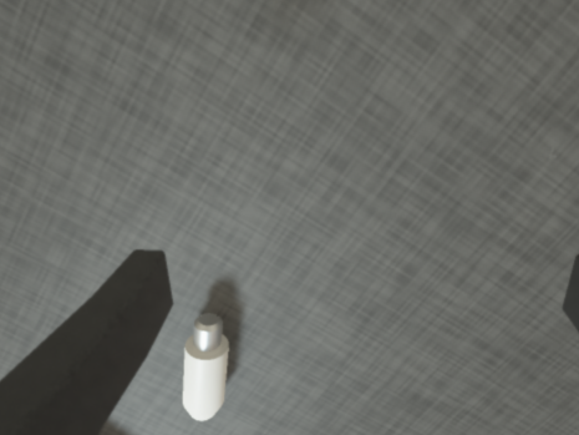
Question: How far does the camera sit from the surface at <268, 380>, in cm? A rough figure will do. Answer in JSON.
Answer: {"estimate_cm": 23}

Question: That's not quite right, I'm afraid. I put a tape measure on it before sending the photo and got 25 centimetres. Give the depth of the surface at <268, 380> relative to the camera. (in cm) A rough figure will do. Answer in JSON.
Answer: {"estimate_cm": 25}

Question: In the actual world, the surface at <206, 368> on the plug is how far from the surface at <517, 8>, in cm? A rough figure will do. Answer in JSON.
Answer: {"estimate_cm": 20}

